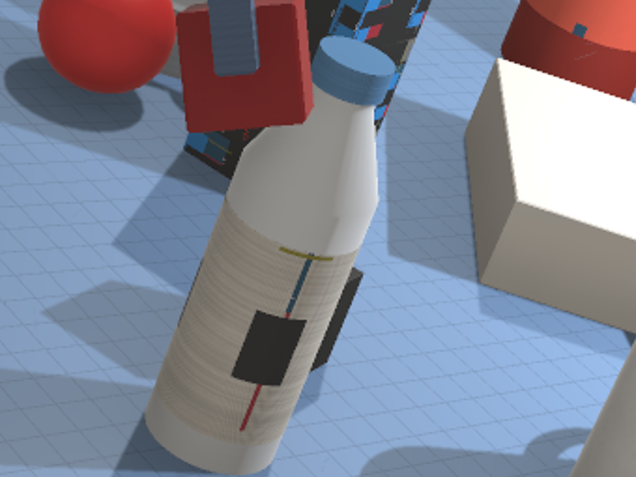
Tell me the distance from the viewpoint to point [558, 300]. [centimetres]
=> 110.7 centimetres.
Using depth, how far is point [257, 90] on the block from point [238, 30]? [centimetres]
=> 2.4 centimetres.
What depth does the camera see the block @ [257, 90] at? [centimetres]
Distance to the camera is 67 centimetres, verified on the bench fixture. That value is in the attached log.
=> 67 centimetres.
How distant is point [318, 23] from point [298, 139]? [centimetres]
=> 24.7 centimetres.
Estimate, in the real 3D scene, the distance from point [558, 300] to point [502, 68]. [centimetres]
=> 17.8 centimetres.
